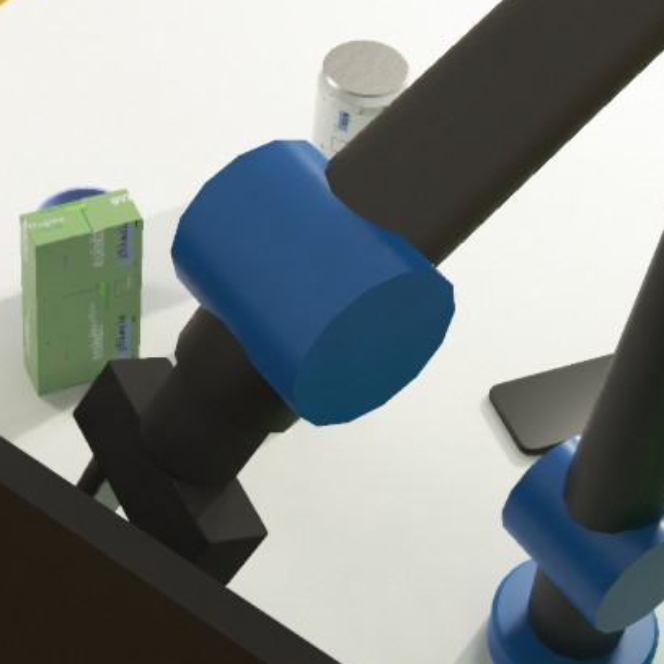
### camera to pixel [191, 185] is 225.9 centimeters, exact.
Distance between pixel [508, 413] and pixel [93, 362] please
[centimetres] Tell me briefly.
39.1 centimeters

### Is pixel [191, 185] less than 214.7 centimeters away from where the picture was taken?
Nope.

